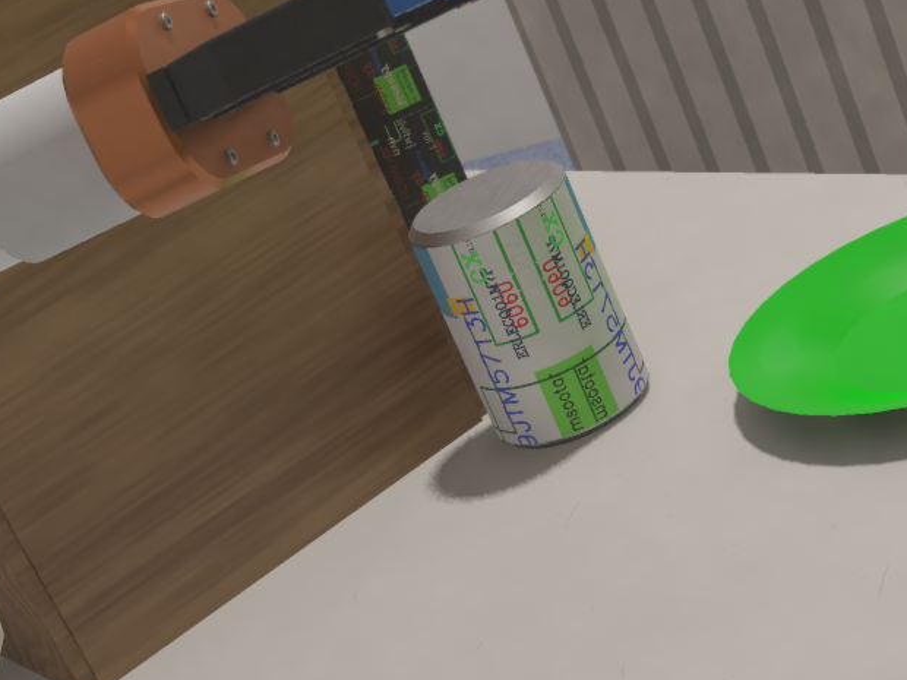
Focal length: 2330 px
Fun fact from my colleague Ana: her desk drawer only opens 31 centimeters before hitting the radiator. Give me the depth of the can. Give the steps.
Real size ≈ 12.5 cm
Edge pixels: (474, 175), (585, 435)
Size in the image = √((585 − 474)² + (435 − 175)²) = 283 px
Depth = focal length × real size / size in the image = 2330 × 12.5 / 283 = 102.9 cm
